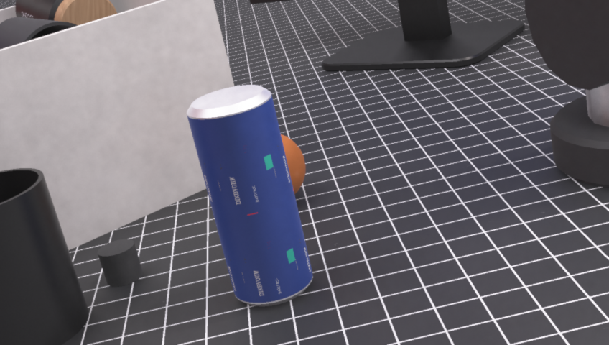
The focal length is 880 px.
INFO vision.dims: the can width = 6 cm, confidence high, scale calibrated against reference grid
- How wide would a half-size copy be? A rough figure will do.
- 3 cm
